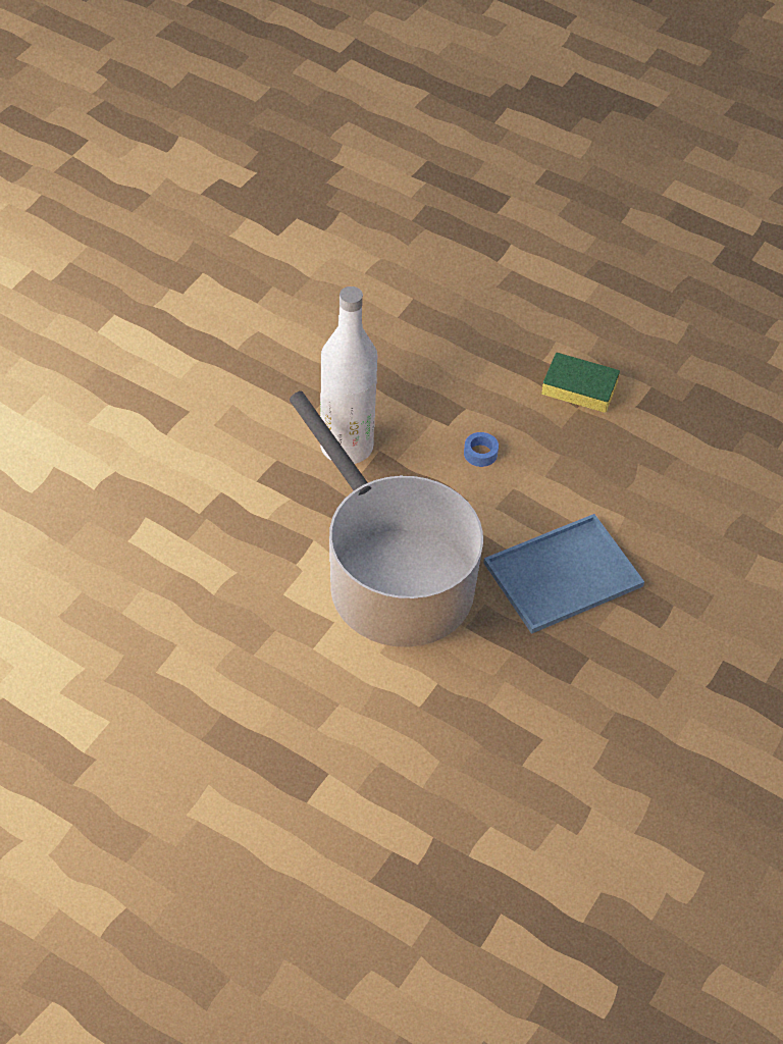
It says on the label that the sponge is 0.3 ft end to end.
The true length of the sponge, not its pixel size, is 0.3 ft.
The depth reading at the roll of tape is 8 ft.
